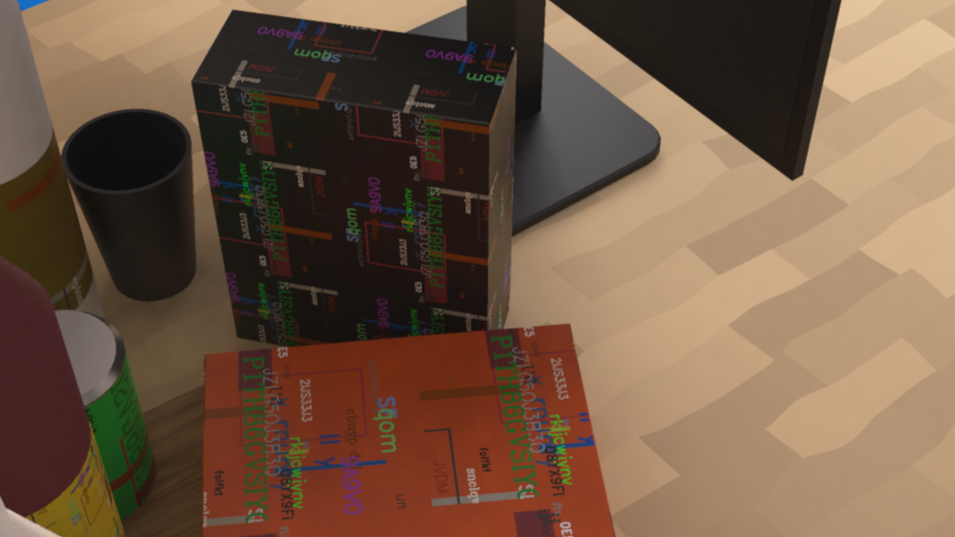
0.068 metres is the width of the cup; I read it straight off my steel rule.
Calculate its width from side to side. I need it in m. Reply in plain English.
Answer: No need to estimate: it's 0.068 metres.
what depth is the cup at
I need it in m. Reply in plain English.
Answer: The depth is 0.873 metres.
